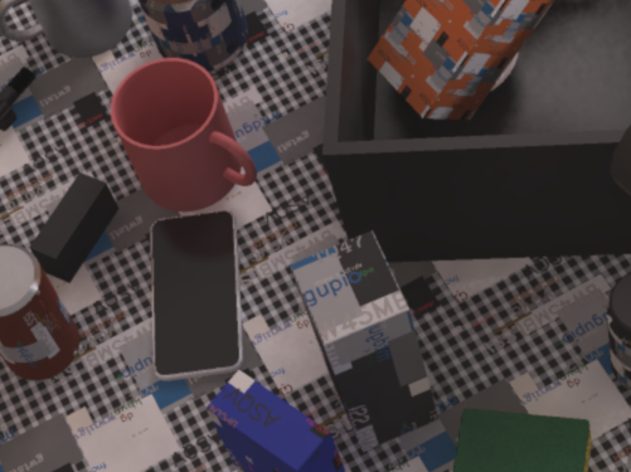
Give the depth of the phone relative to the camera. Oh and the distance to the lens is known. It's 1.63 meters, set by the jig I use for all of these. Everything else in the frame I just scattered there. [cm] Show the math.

Depth = 163.0 cm (from the question)
So the depth is 163.0 cm.
